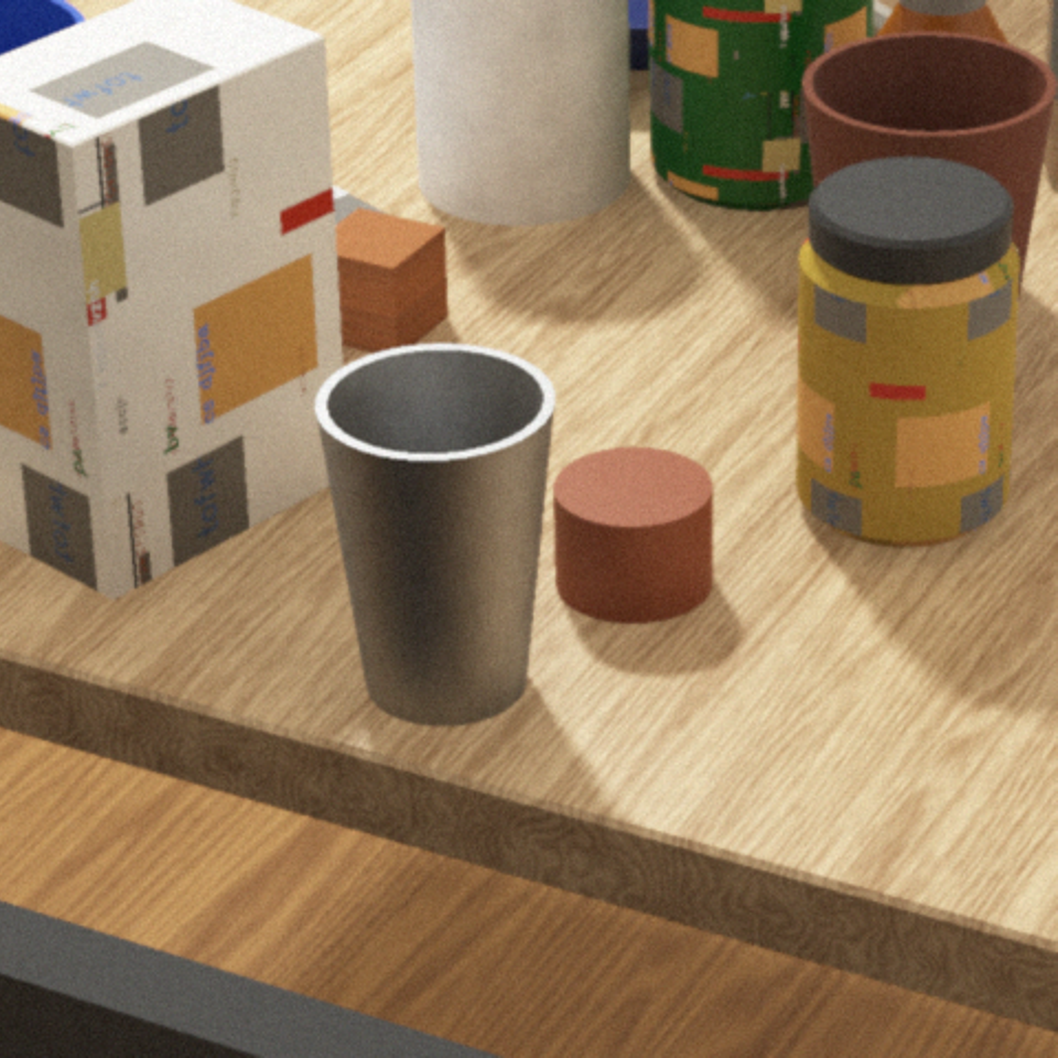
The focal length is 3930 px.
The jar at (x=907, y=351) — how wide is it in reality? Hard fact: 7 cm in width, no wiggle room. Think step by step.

True size ≈ 7.0 cm (given)
No estimate is needed, so the answer is 7.0 cm.
